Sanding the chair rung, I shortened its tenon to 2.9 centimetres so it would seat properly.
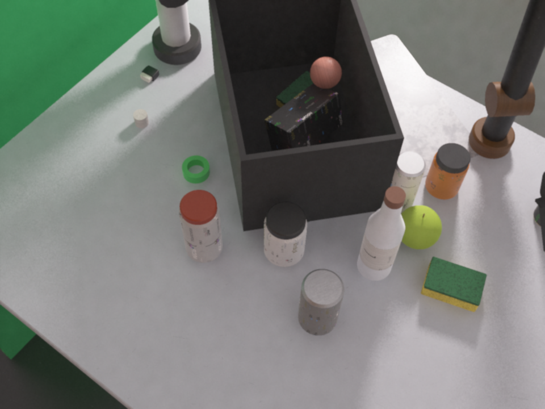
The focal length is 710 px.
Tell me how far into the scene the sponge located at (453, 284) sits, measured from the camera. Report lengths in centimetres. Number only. 118.9
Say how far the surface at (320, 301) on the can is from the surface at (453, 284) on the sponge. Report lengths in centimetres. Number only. 26
